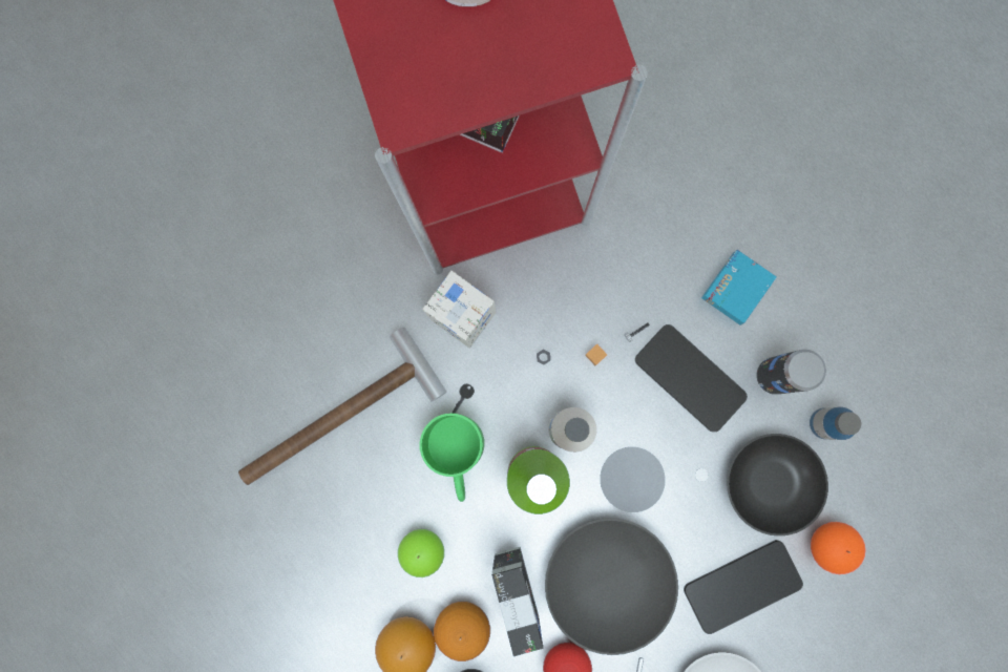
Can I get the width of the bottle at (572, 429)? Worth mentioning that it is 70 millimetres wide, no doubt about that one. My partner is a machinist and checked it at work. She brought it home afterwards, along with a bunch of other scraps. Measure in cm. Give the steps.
Physical span = 7.0 cm (your figure)
No estimate is needed, so the answer is 7.0 cm.
